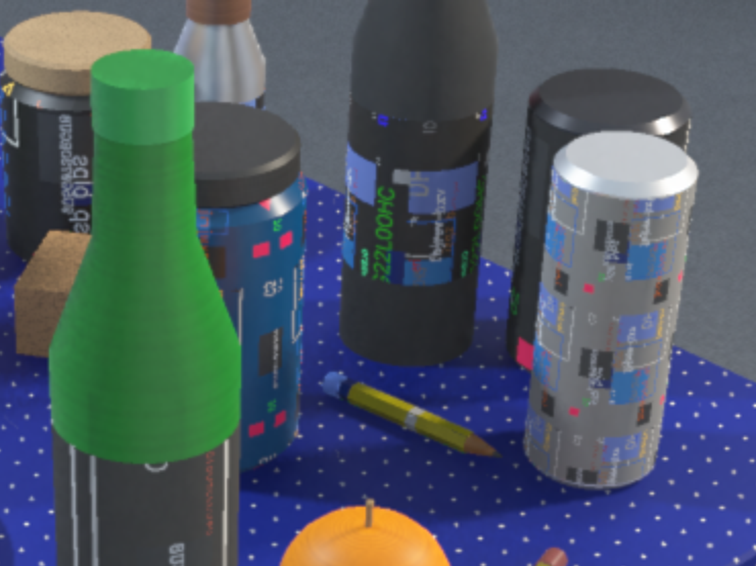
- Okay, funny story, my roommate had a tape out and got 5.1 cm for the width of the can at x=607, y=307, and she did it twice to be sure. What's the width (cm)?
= 5.1
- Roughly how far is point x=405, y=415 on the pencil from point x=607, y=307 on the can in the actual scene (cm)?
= 11.2
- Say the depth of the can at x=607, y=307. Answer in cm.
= 80.1
